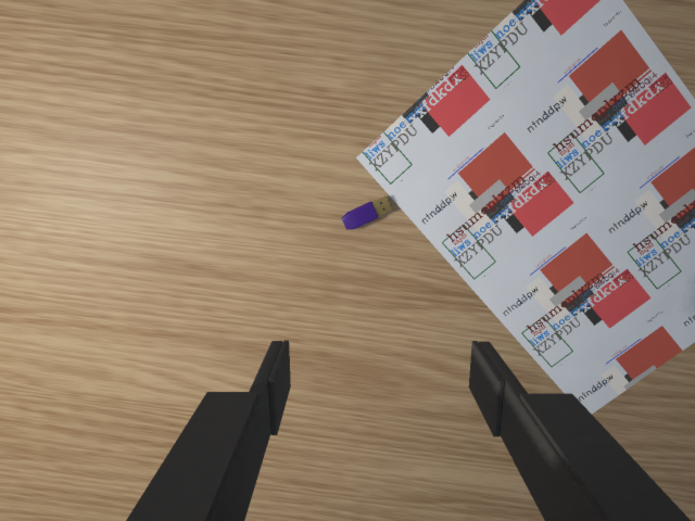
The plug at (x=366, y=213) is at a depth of 32.4 centimetres.
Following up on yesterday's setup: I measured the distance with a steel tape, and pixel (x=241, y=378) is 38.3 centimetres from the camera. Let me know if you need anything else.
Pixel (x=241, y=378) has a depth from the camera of 38.3 centimetres.
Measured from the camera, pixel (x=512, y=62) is 31.7 centimetres away.
